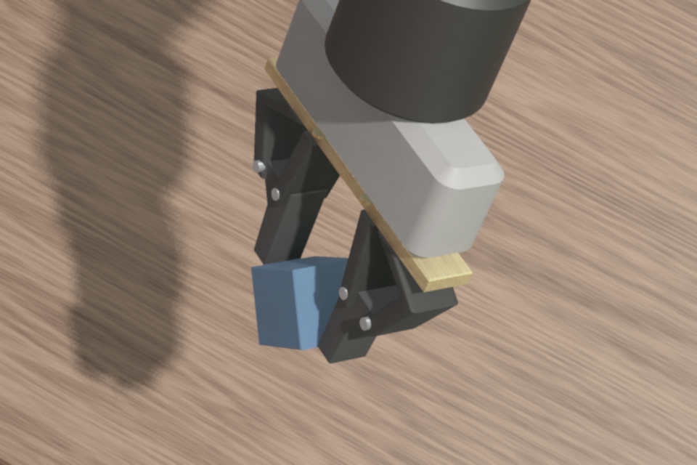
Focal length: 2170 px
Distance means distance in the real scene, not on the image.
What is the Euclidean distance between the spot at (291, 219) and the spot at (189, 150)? about 27.7 cm
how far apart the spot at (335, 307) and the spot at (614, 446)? about 29.6 cm
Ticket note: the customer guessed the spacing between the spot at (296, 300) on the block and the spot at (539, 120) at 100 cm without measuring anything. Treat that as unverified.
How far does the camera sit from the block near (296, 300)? about 77.5 cm
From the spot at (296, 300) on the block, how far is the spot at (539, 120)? about 31.8 cm
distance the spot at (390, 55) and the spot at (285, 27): about 39 cm
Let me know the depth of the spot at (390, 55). about 69 cm
